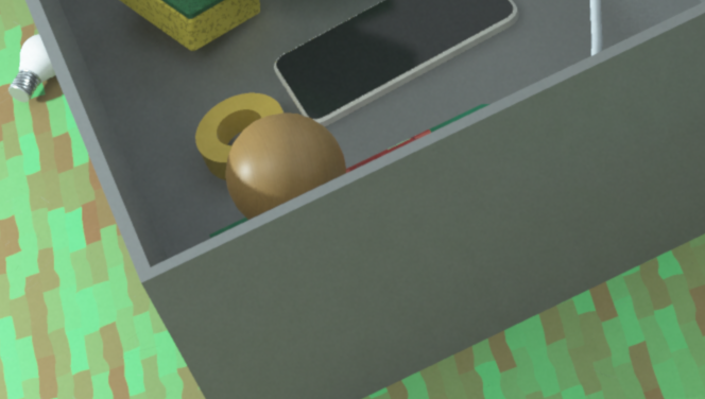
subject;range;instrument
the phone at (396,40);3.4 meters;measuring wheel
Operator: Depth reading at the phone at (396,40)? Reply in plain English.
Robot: The stated value is 3.4 meters.
